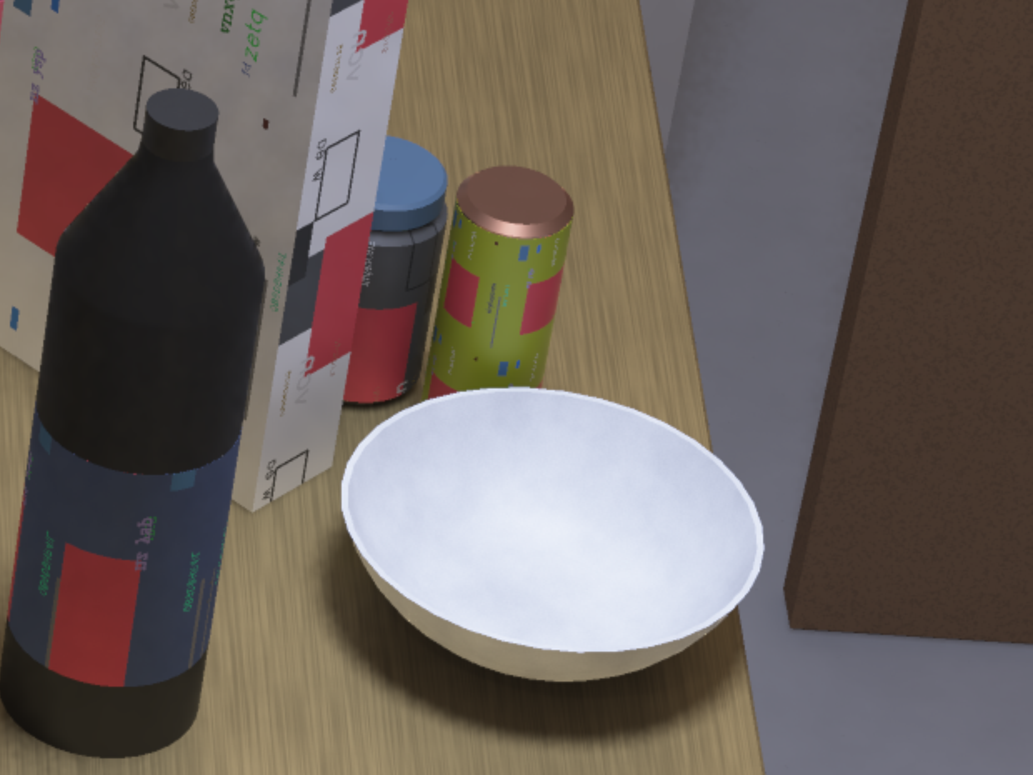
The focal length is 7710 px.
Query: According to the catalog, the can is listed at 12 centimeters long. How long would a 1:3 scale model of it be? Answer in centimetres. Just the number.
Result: 4
